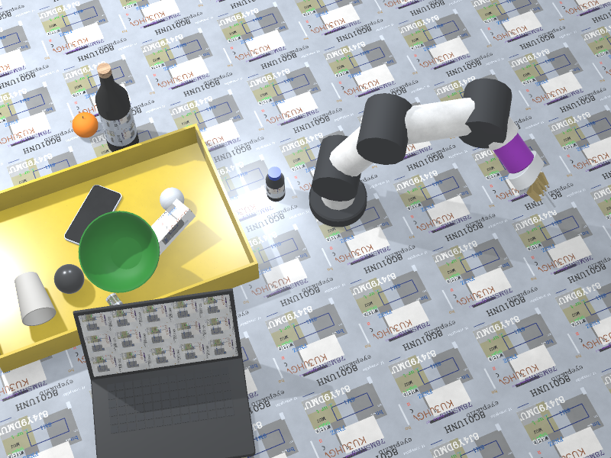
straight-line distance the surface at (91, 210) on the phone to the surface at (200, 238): 0.27 meters
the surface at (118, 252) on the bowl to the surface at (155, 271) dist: 0.1 meters
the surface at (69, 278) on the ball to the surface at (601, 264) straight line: 1.2 meters
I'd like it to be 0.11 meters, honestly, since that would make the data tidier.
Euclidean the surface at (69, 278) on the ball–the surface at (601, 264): 1.2 meters
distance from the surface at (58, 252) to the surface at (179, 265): 0.28 meters
